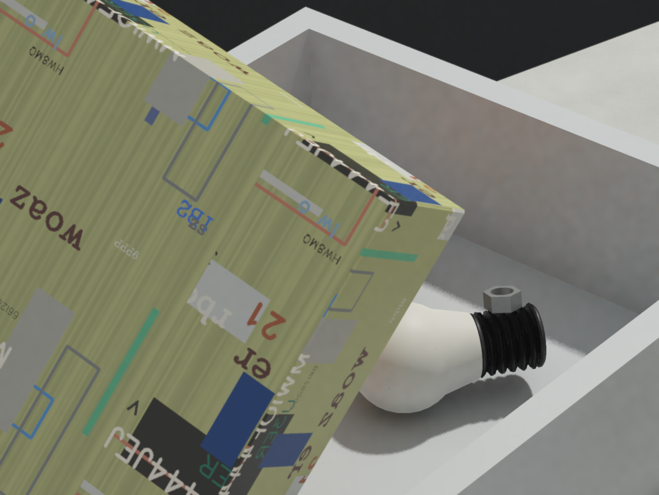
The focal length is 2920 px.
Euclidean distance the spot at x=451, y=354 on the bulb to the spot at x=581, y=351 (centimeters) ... 7.4
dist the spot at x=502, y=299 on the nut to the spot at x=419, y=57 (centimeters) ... 14
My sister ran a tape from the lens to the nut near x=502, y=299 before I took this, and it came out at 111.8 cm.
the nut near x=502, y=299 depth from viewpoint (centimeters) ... 111.8
